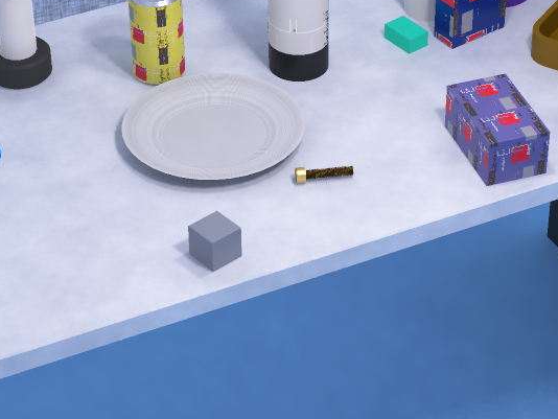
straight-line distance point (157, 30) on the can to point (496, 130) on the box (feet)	1.4
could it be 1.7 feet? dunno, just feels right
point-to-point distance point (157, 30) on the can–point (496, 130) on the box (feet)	1.4
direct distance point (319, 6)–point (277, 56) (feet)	0.3
